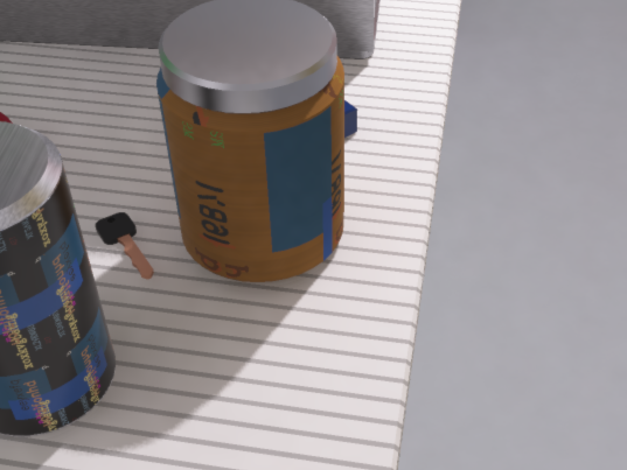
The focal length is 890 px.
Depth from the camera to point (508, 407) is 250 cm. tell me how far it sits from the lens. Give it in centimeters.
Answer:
250
